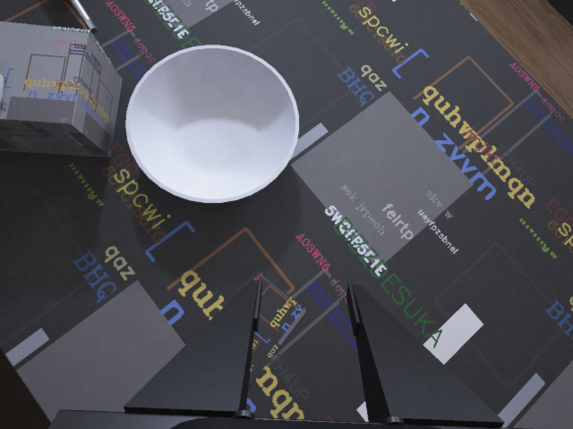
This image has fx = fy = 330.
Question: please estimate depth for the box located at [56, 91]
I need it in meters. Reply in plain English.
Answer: Approximately 0.233 m.

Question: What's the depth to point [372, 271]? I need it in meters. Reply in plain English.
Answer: Its depth is about 0.291 m.

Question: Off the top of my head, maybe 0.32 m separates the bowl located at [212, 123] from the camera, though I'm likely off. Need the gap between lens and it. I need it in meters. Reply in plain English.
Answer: Estimated at 0.301 m.

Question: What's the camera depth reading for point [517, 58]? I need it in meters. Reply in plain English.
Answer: About 1.141 m from the camera.

